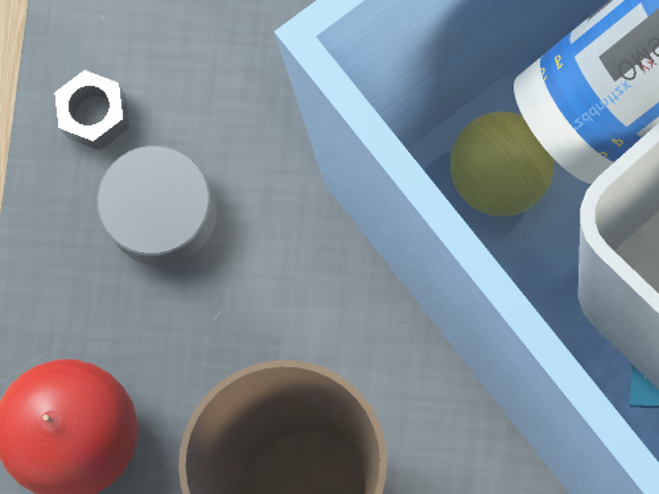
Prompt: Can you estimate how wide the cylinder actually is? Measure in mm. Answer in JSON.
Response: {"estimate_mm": 55}

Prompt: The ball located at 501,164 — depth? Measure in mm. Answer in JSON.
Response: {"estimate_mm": 853}

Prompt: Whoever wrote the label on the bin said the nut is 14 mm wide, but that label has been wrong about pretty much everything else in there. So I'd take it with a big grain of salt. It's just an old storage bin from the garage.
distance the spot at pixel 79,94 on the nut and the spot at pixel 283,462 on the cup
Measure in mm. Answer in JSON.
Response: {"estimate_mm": 214}

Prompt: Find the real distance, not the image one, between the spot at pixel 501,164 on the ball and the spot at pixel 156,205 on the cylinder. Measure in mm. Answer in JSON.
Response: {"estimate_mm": 171}

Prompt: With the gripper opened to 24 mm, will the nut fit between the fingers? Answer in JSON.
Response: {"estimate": false}

